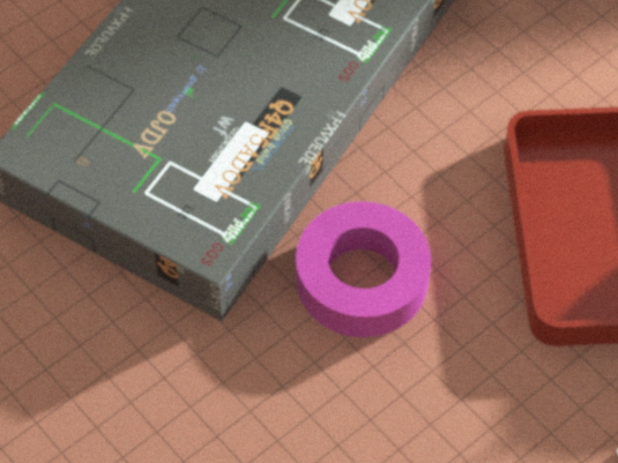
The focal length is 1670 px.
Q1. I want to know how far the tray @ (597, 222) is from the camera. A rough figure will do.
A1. 77 centimetres

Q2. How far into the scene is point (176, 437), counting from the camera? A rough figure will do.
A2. 71 centimetres

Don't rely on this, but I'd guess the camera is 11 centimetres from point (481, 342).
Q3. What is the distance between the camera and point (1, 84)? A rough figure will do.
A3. 81 centimetres

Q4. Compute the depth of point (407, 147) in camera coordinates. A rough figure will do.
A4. 80 centimetres

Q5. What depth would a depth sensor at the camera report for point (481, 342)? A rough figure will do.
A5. 74 centimetres

